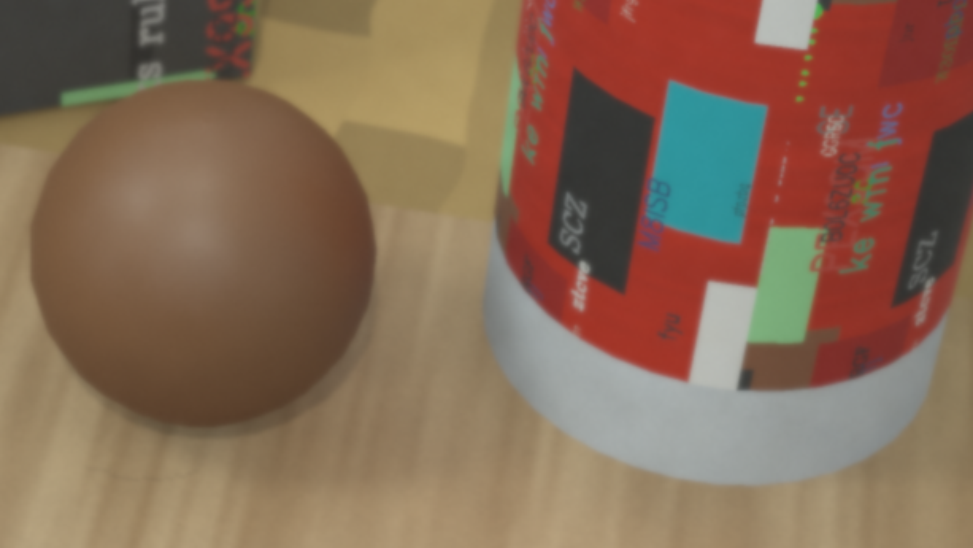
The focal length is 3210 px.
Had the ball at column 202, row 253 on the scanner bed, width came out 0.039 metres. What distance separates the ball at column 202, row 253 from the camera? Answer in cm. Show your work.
True size ~ 3.9 cm (given)
Opposite edges: (30, 253), (375, 253)
Size in pixels = 375 - 30 = 345 px
Distance from the camera = focal length * true size / size in pixels = 3210 * 3.9 / 345 = 36.3 cm
